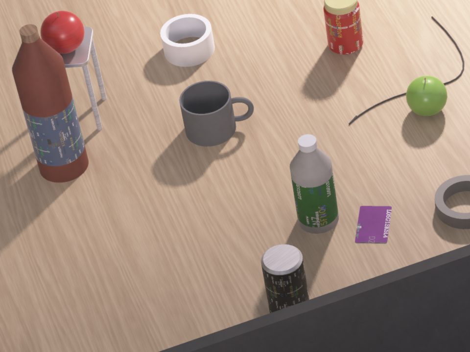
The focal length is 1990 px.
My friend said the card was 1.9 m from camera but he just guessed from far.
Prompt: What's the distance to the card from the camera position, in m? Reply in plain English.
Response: The card is at a depth of 3.32 m.

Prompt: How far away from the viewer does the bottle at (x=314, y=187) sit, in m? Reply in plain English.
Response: The depth of the bottle at (x=314, y=187) is 3.24 m.

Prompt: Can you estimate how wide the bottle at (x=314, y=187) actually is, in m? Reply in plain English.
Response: The bottle at (x=314, y=187) has a width of 0.07 m.

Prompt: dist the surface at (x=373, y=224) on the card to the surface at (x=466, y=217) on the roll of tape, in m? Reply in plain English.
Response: The surface at (x=373, y=224) on the card and the surface at (x=466, y=217) on the roll of tape are 0.16 m apart.

